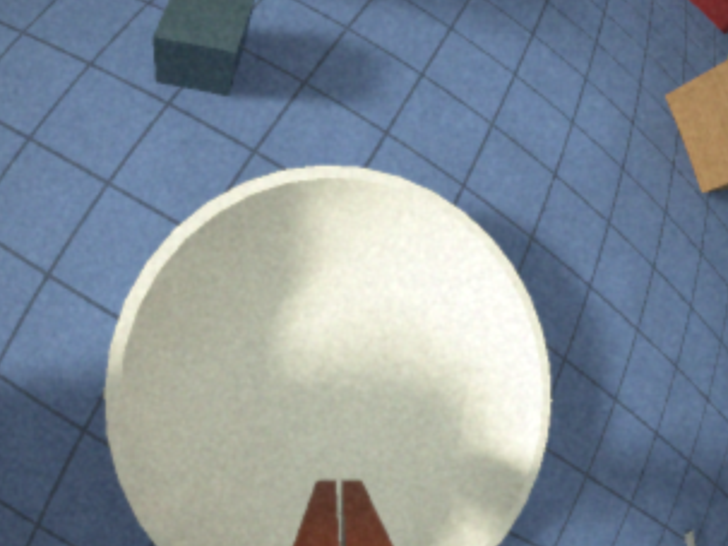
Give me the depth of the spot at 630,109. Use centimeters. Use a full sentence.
The spot at 630,109 has a depth from the camera of 19.2 cm.
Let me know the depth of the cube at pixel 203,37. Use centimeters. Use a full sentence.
Relative to the camera, the cube at pixel 203,37 sits at a depth of 11.2 cm.
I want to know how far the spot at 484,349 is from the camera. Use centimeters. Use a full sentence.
The distance between the lens and the spot at 484,349 is 13 cm.
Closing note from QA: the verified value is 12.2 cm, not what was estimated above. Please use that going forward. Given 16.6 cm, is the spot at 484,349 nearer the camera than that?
yes
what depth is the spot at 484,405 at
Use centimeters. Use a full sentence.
The z-distance from the camera to the spot at 484,405 is 12 cm.
